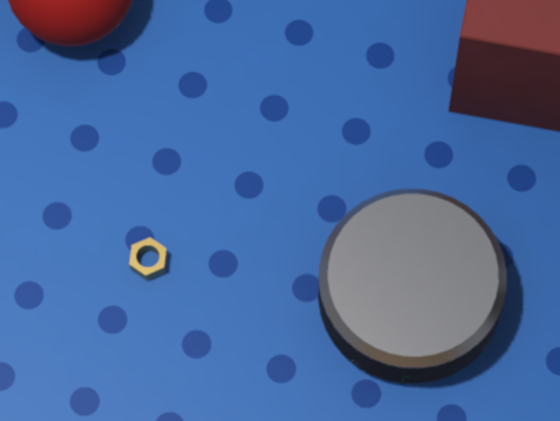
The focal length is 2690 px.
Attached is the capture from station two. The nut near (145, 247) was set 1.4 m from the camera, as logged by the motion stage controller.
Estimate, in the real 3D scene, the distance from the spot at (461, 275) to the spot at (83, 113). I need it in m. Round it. 0.2 m.
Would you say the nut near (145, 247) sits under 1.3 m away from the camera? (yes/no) No.
